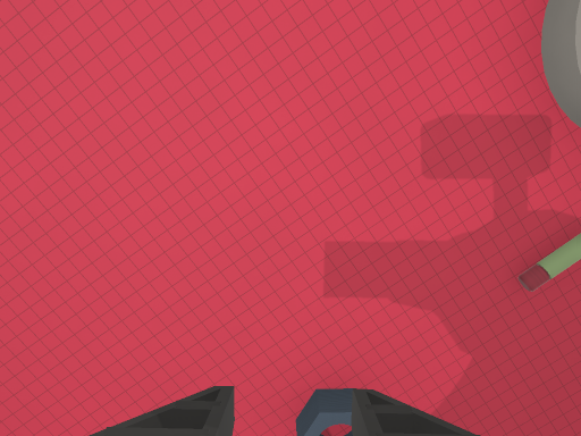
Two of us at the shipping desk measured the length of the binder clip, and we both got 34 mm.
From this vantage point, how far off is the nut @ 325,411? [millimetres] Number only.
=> 224
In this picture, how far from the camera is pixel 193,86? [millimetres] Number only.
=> 205
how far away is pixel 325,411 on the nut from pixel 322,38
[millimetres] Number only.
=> 183
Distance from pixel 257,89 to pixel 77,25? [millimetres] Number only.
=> 85
